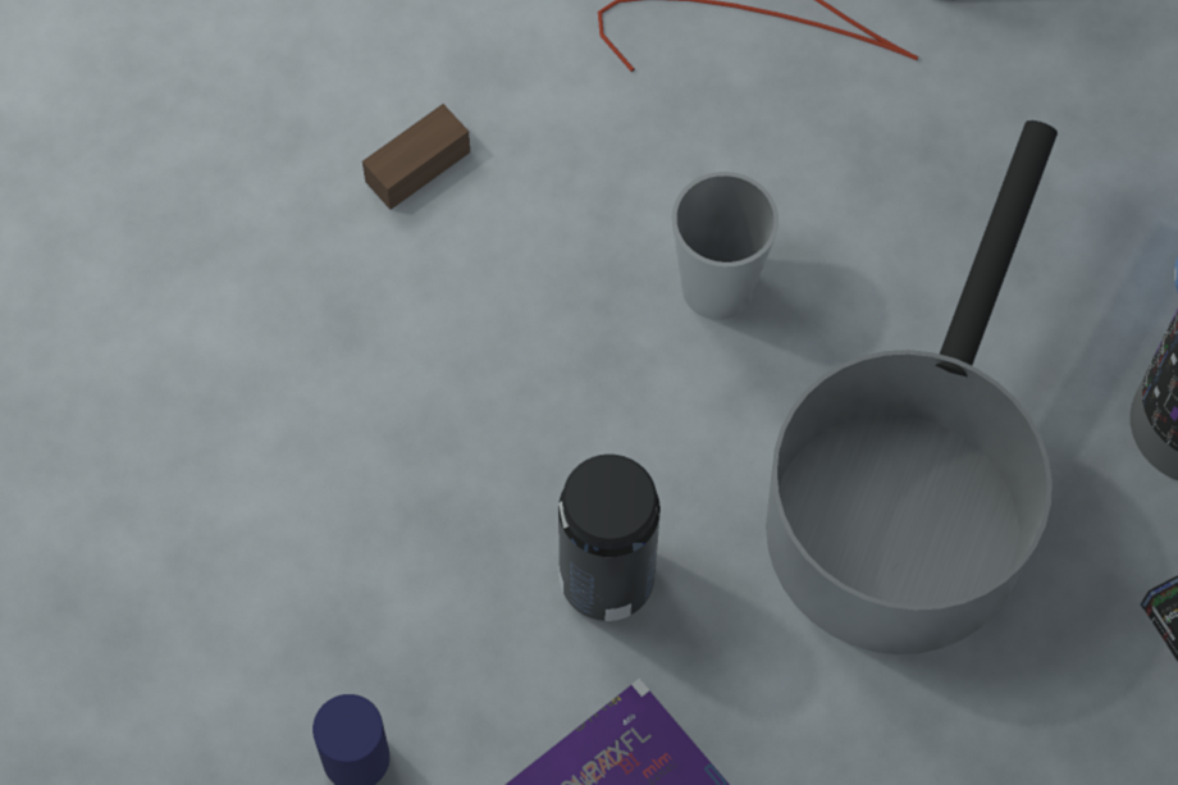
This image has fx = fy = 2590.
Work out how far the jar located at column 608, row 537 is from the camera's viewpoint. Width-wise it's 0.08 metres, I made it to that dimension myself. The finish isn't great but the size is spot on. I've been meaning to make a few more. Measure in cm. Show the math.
Actual span = 8.0 cm (as stated)
Edges: (558, 537), (657, 537)
Span in the image = 657 − 558 = 99 px
Distance from the camera = focal length × actual span / span in the image = 2590 × 8.0 / 99 = 209.3 cm
